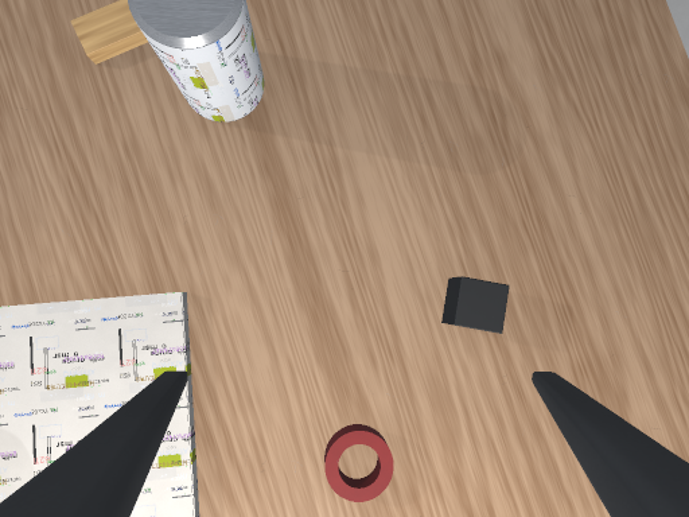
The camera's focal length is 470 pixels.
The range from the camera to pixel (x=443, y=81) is 402 millimetres.
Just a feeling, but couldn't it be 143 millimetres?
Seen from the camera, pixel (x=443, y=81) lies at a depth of 402 millimetres.
